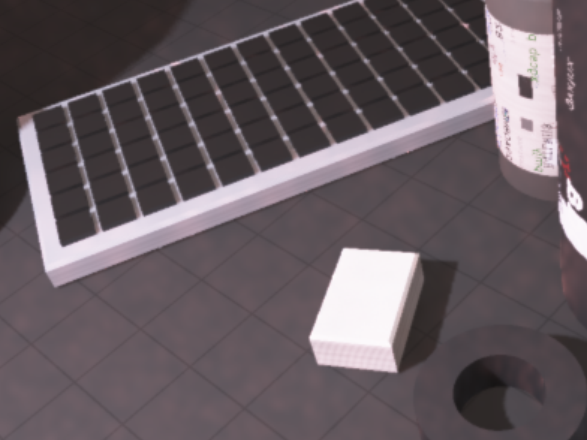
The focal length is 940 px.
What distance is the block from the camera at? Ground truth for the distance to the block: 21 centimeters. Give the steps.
Distance from the camera = 21.0 cm, as given
No estimate is needed, so the answer is 21.0 cm.
